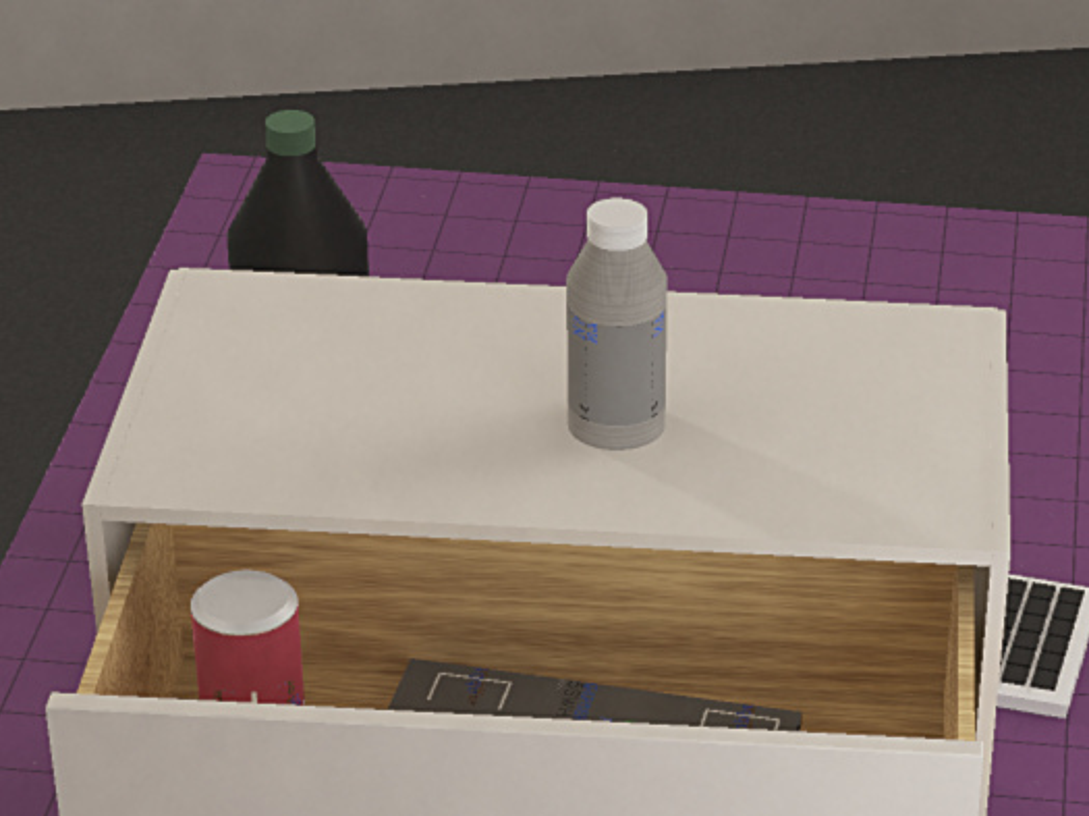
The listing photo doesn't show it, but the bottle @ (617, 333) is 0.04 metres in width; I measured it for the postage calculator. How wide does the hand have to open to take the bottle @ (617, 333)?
0.04 metres

